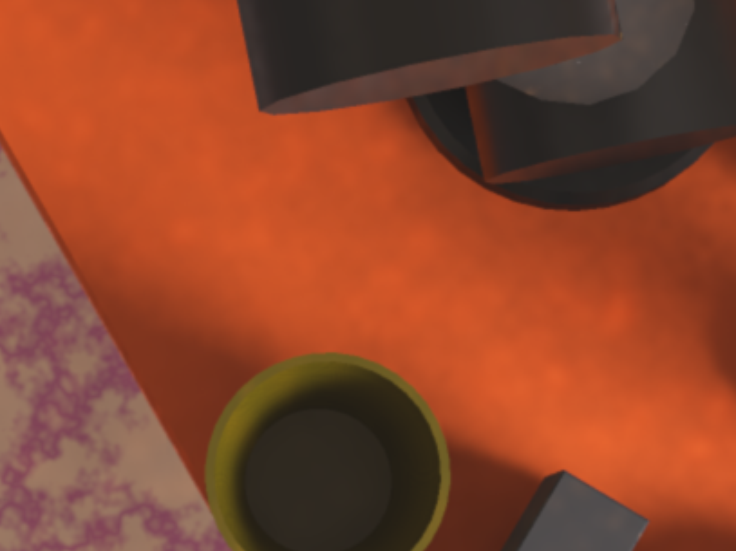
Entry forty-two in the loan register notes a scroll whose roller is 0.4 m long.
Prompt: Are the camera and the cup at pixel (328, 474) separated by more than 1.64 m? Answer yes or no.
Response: yes

